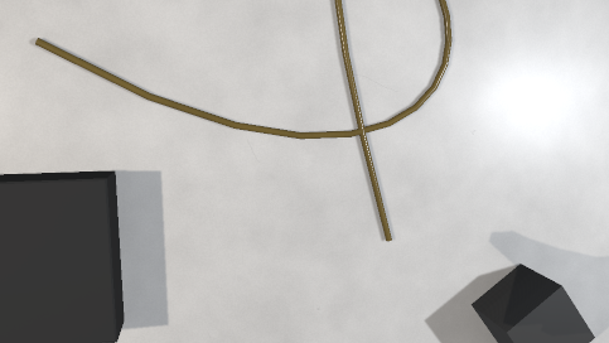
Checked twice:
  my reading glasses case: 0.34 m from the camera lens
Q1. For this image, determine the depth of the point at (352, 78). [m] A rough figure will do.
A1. 0.28

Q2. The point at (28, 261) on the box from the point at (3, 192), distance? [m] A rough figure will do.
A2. 0.03

